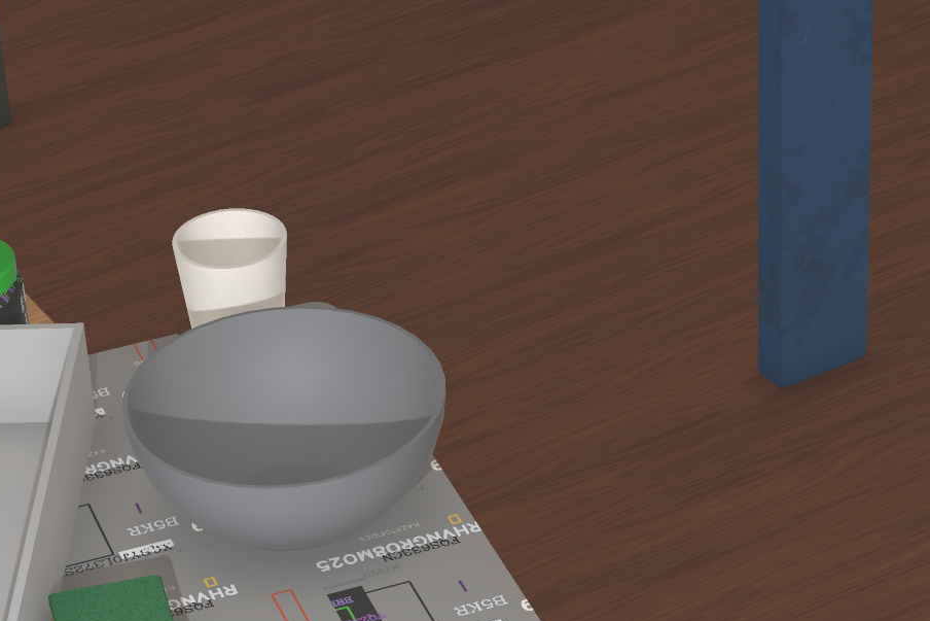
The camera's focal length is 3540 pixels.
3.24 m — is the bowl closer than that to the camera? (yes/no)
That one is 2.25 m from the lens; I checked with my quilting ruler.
Yes.

